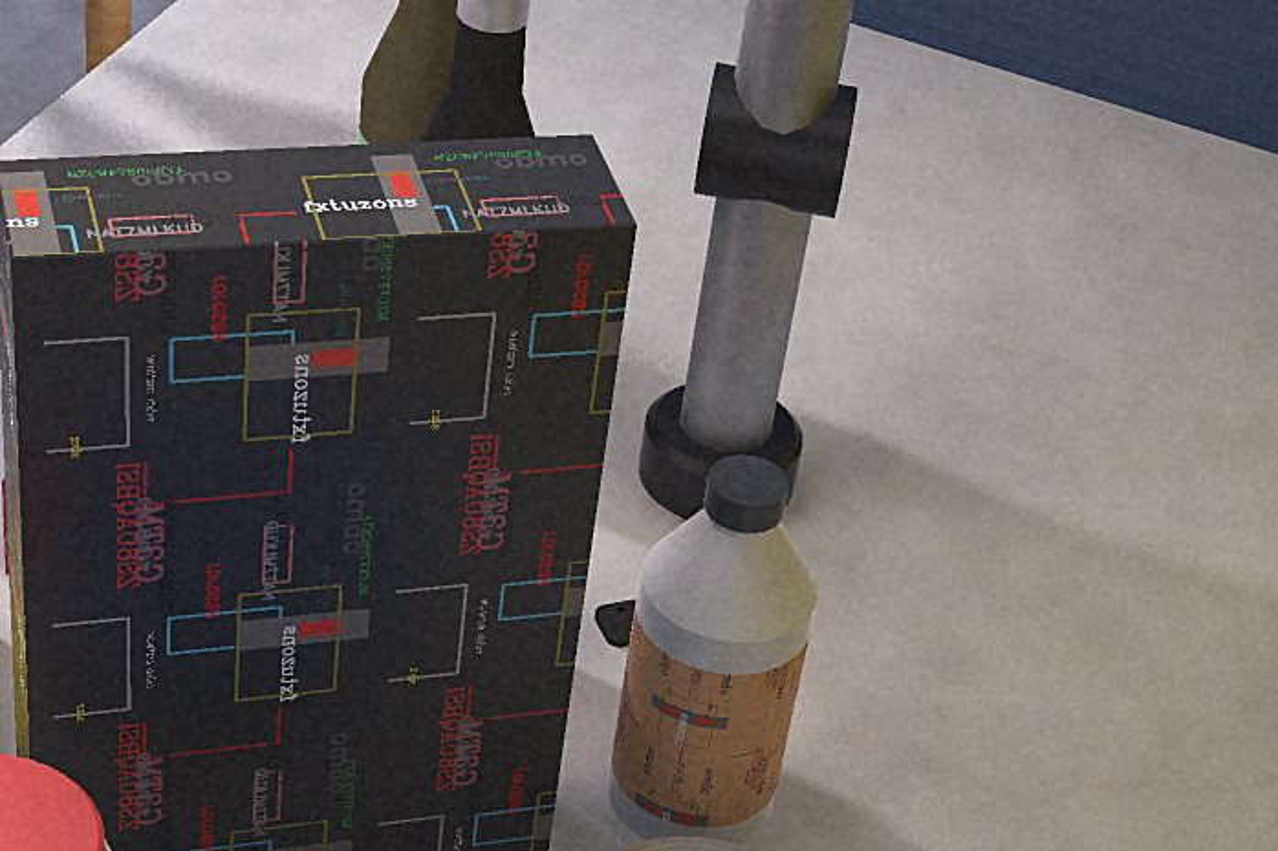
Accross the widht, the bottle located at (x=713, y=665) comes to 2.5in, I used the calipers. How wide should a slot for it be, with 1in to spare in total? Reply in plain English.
That comes to 3.5in.
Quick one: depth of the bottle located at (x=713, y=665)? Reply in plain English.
The distance from the camera to the bottle located at (x=713, y=665) is 37.6in.
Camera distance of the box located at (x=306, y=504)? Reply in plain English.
The z-distance from the camera to the box located at (x=306, y=504) is 33.3in.
